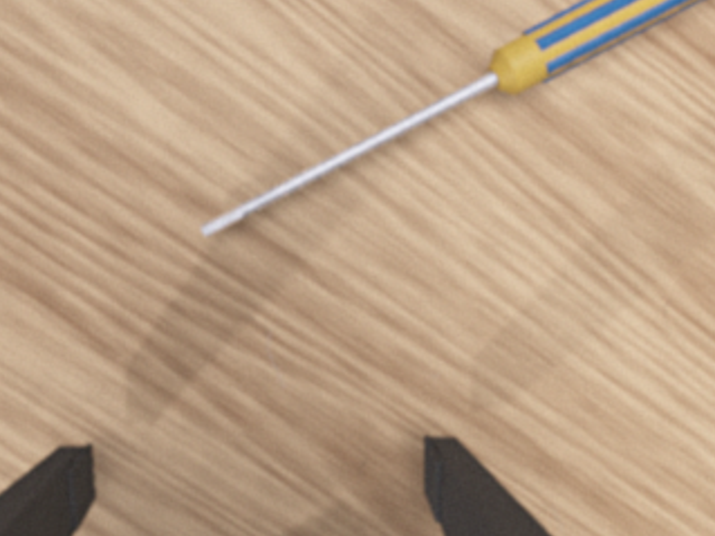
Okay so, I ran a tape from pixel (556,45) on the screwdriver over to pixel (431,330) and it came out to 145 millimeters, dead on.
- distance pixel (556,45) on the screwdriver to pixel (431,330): 145 millimeters
